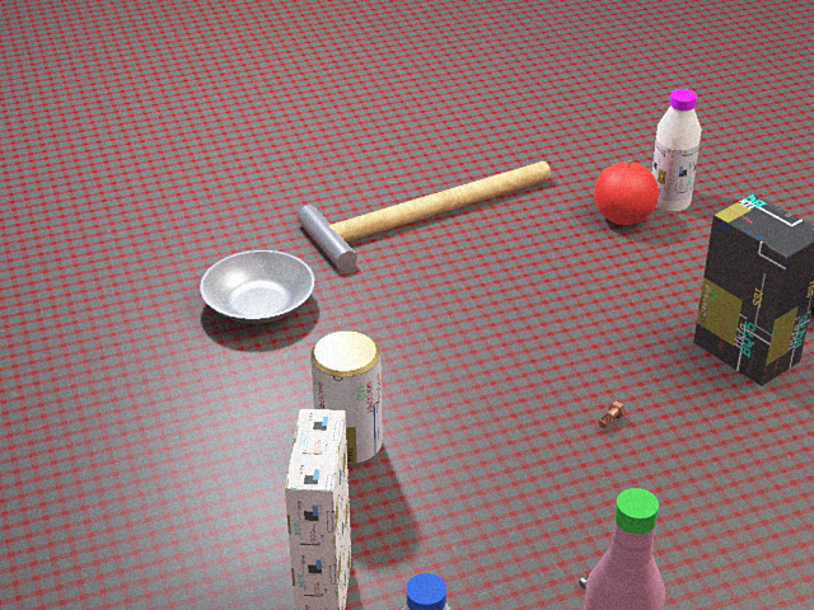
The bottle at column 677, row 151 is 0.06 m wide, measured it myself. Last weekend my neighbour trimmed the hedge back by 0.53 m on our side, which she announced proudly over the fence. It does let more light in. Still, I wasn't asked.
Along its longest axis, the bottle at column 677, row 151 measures 0.18 m.
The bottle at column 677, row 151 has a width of 0.06 m.
